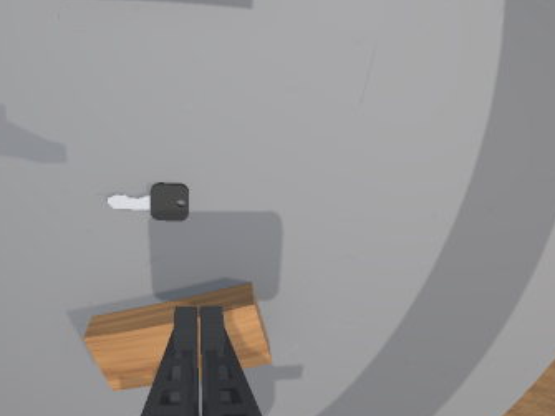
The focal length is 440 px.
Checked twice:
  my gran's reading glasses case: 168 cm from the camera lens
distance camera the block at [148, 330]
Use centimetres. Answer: 22
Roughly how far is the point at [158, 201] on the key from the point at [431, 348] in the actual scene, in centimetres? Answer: 21
